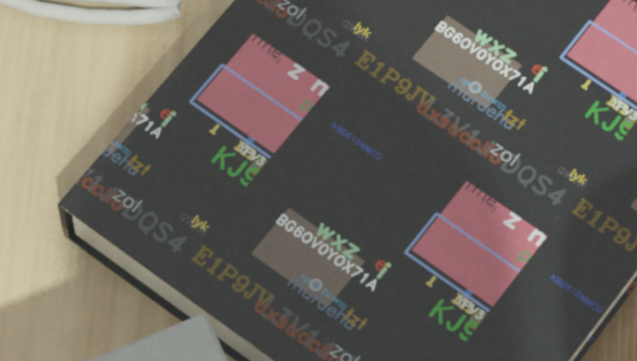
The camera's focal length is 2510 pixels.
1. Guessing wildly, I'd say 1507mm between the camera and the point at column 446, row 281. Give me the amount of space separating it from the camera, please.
616mm
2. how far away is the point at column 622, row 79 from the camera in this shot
638mm
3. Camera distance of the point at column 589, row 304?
614mm
